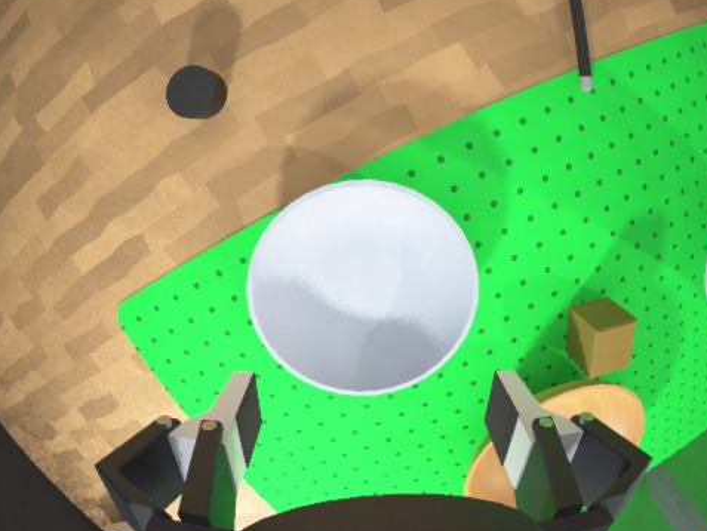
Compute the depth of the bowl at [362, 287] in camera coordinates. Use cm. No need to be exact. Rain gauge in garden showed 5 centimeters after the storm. 22 centimeters
